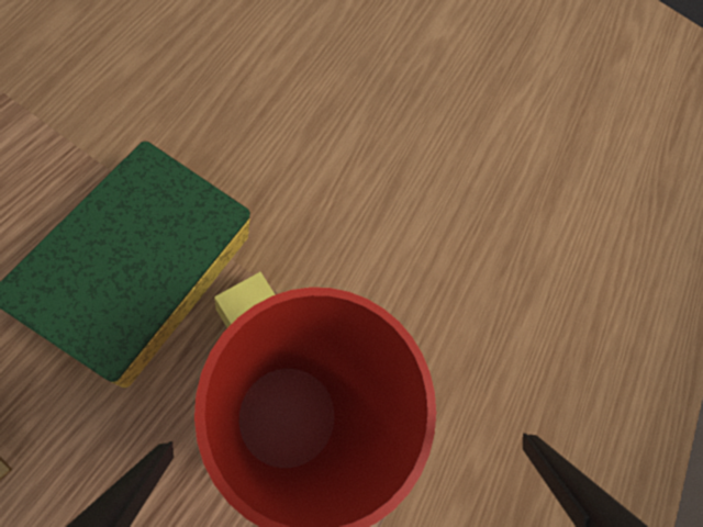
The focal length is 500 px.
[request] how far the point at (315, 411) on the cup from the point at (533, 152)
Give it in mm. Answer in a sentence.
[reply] The point at (315, 411) on the cup and the point at (533, 152) are 233 millimeters apart.
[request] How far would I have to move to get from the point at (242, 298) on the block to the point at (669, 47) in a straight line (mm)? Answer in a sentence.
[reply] The straight-line distance between the point at (242, 298) on the block and the point at (669, 47) is 416 millimeters.
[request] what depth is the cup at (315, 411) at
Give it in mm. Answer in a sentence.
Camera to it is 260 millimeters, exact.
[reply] The distance between the lens and the cup at (315, 411) is 260 millimeters.
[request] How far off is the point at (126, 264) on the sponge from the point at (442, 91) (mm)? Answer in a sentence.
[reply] The Euclidean distance from the point at (126, 264) on the sponge to the point at (442, 91) measures 239 millimeters.
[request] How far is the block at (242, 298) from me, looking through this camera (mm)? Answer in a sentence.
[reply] Seen from the camera, the block at (242, 298) lies at a depth of 248 millimeters.
